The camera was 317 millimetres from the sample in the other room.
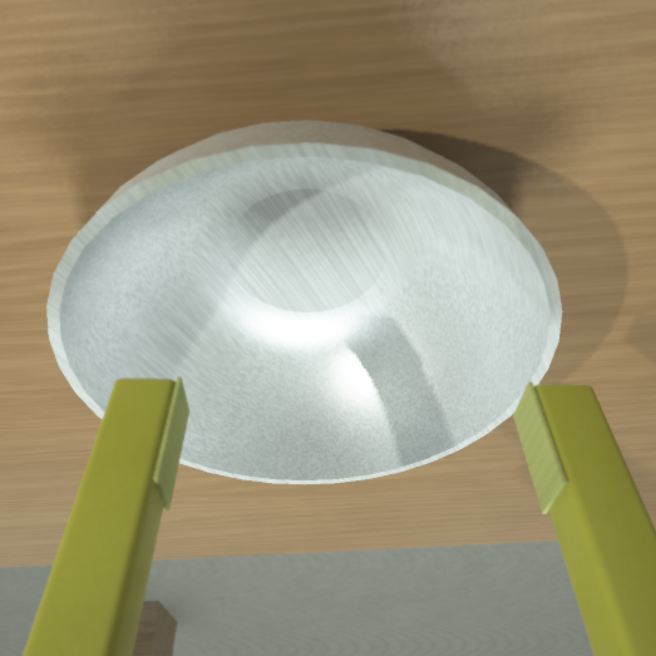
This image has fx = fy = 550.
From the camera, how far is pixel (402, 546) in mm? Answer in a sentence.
The range from the camera to pixel (402, 546) is 390 millimetres.
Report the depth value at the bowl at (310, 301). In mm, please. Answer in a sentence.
Along the camera's viewing axis, the bowl at (310, 301) is 206 millimetres out.
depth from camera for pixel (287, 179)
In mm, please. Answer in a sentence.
The distance from the camera to pixel (287, 179) is 167 millimetres.
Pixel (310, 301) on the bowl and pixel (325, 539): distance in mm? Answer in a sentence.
Going straight from pixel (310, 301) on the bowl to pixel (325, 539) covers 231 millimetres.
